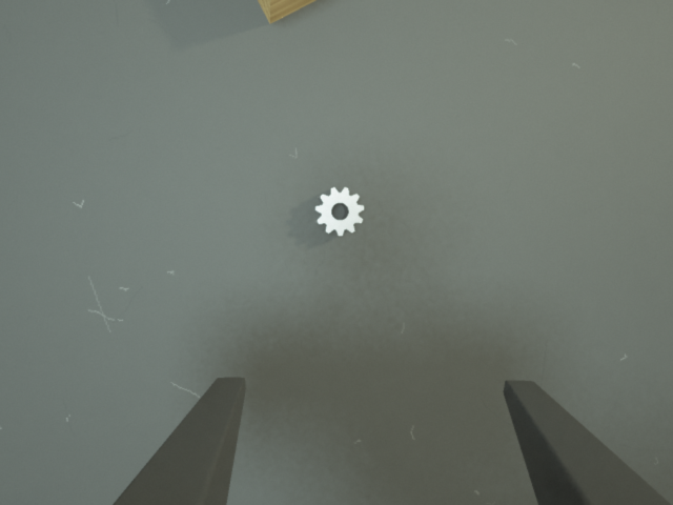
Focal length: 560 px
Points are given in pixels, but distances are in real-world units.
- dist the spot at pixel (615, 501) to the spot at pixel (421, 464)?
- 21.2 centimetres
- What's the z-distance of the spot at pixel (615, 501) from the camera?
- 8.6 centimetres
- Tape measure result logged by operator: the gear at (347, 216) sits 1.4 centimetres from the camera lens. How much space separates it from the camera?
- That 1.4 centimetres doesn't fit this picture. I'd estimate 25.8 centimetres.
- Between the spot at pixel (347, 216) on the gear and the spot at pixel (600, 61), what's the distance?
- 15.3 centimetres
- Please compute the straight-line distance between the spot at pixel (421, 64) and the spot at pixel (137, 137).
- 13.9 centimetres
